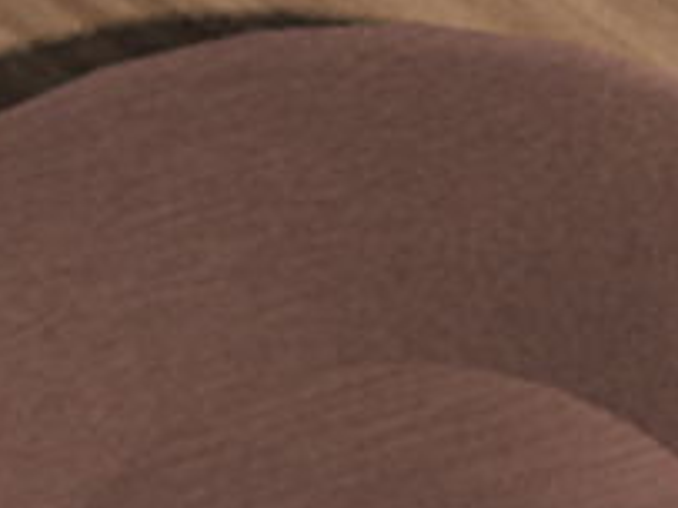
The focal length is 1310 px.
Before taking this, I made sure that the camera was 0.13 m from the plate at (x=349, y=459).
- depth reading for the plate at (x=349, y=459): 0.13 m
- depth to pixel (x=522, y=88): 0.109 m
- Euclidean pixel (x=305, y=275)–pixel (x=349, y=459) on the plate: 0.02 m
